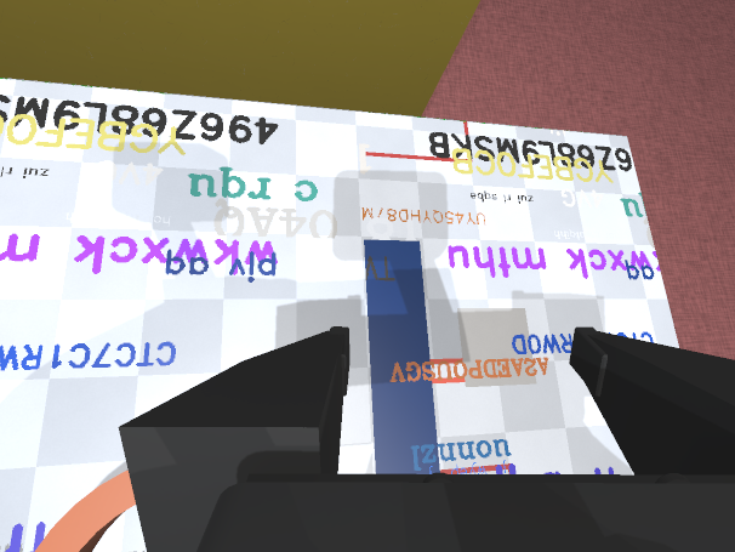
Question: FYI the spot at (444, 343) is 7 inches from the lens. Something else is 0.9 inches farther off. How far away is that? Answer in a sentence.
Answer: That would be 7.9 inches.

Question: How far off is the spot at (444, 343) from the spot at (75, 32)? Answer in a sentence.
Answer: I get 19.4 inches.

